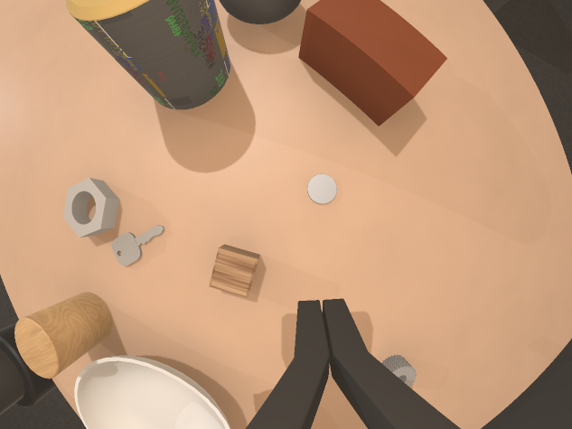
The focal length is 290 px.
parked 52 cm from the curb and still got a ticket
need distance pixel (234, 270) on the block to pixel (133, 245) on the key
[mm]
84
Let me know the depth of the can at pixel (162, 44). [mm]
108
